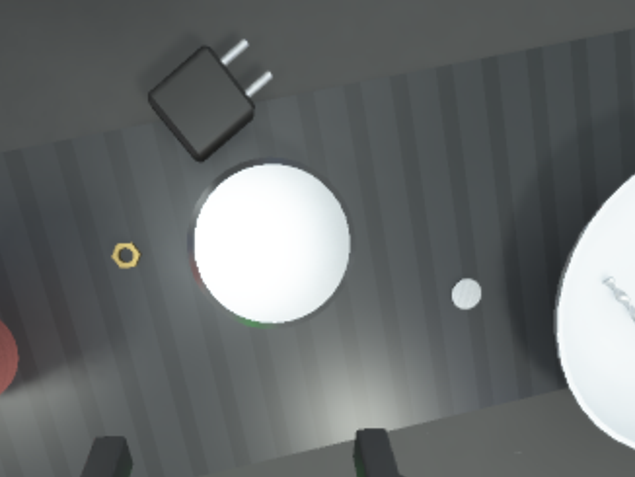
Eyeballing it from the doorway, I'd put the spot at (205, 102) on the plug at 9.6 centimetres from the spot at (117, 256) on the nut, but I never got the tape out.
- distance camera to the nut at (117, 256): 24.2 centimetres
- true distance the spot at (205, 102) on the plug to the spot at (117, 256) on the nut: 9.1 centimetres
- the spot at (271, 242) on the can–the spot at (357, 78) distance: 10.8 centimetres
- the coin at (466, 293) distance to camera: 28.4 centimetres
